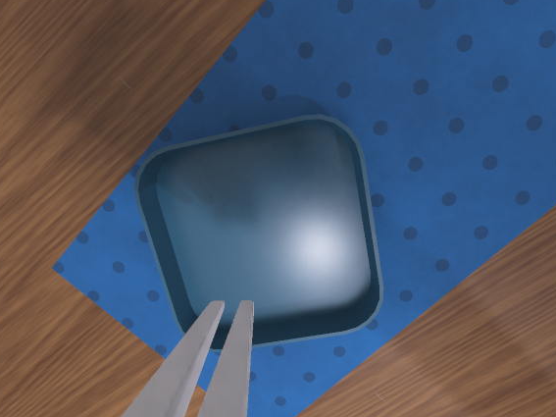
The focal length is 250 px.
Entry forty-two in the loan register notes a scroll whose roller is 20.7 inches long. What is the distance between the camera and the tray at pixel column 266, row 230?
About 7 inches from the camera.

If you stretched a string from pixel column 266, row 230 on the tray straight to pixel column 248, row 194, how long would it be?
It's about 1.1 inches.

